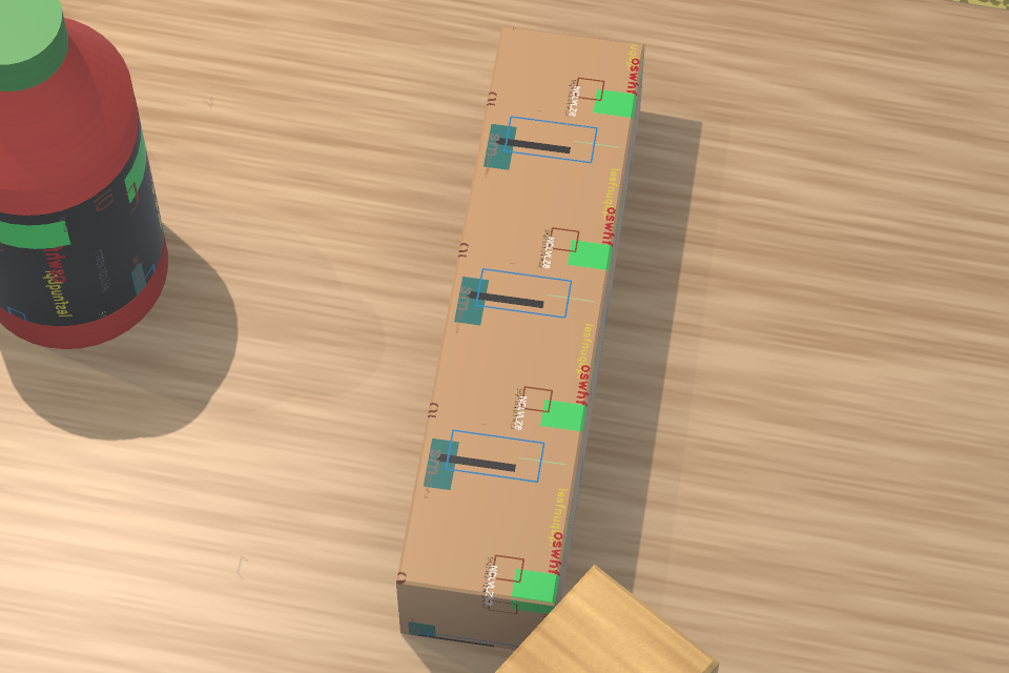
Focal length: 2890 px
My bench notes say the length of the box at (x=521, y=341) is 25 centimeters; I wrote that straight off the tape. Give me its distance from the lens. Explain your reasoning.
Actual size: about 25.0 cm, as given
Edge pixels: (470, 643), (568, 35)
Size in the image = sqrt((568 - 470)^2 + (643 - 35)^2) = 616 px
Depth = focal length * actual size / size in the image = 2890 * 25.0 / 616 = 117.3 cm
